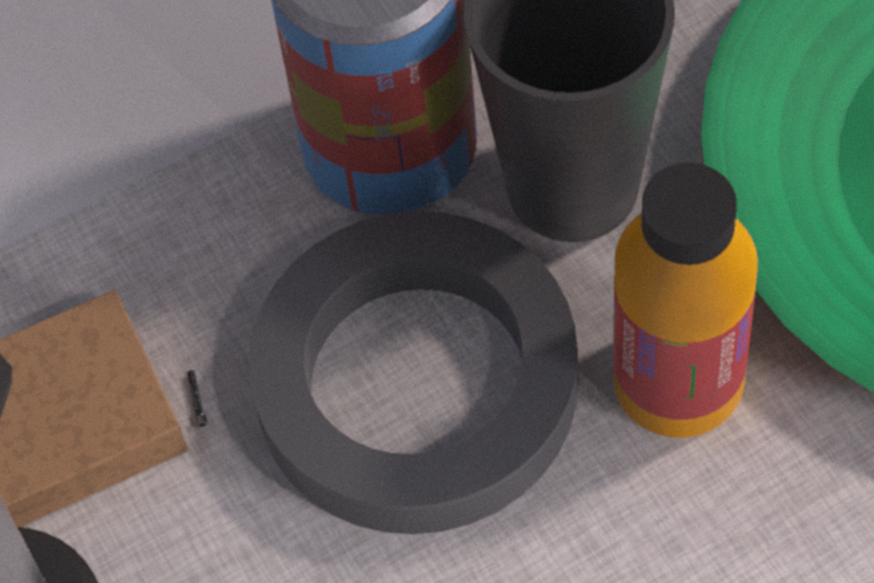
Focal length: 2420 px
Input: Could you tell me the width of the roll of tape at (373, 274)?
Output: About 11.3 centimeters
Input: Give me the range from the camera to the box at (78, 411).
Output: About 83.2 centimeters
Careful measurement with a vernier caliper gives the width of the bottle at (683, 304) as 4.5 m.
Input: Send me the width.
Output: It looks closer to 4.5 centimeters, so I'd double-check that 4.5 m.
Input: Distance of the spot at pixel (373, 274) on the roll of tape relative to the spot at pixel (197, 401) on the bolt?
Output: About 7.6 centimeters
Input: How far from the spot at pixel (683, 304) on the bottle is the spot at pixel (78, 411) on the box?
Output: About 21.9 centimeters
